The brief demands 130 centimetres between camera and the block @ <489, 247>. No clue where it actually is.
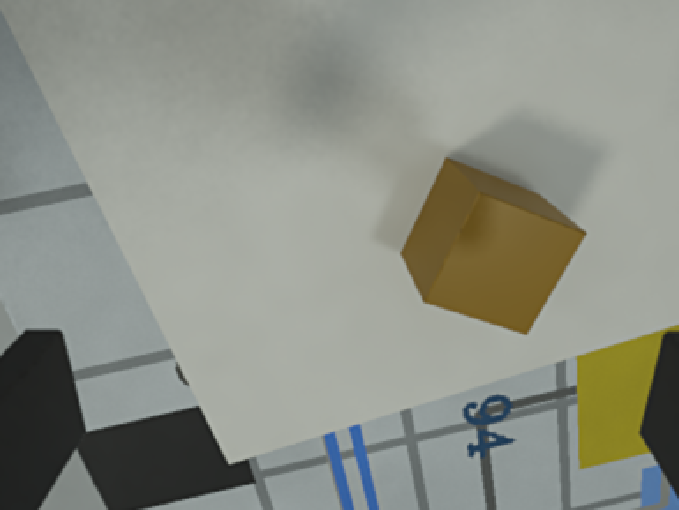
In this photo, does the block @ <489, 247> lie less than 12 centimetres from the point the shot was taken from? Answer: No.
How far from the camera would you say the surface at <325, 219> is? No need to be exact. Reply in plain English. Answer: Approximately 17 centimetres.
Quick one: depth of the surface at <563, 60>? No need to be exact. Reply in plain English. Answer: Looks like 16 centimetres.
